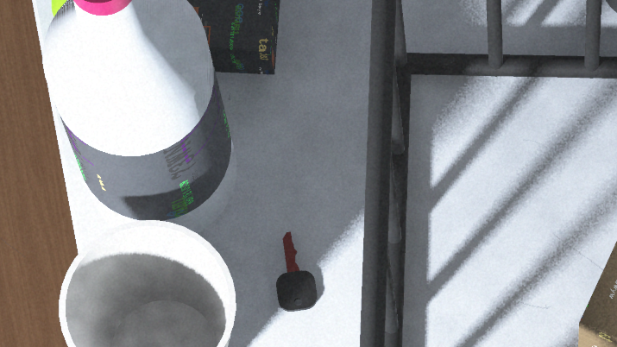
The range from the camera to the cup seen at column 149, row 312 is 2.02 meters.
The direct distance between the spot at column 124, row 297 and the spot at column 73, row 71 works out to 0.2 meters.
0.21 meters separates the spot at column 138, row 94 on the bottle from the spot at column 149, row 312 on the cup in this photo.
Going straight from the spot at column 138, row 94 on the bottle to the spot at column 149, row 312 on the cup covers 0.21 meters.
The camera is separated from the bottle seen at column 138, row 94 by 1.83 meters.
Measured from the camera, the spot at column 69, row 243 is 2.71 meters away.
